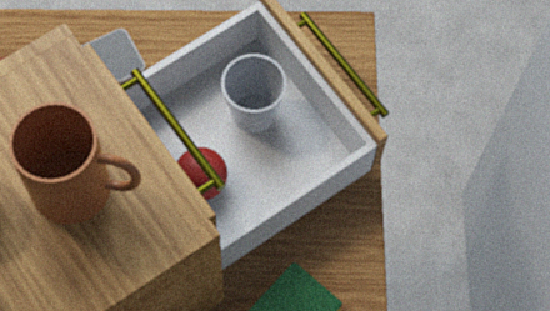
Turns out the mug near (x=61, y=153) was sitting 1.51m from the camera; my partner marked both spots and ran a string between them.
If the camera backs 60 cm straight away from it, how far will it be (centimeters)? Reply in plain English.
Going by the figure you gave, it's 211 cm.

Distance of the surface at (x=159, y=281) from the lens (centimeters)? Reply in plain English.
The camera is 147.8 cm from the surface at (x=159, y=281).

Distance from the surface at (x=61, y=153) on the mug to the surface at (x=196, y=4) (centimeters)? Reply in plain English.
159.6 cm

